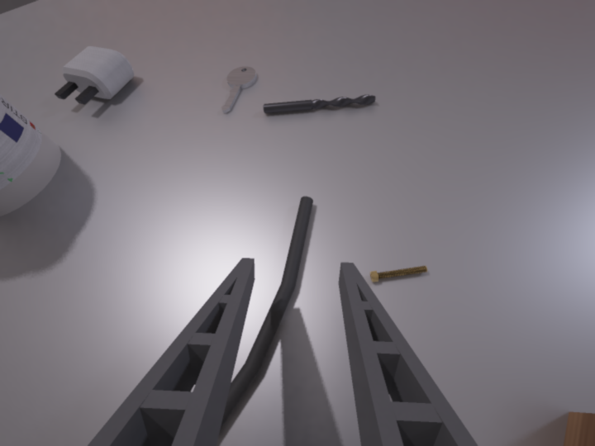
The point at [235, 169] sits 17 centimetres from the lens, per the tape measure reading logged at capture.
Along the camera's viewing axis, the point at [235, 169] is 17 centimetres out.
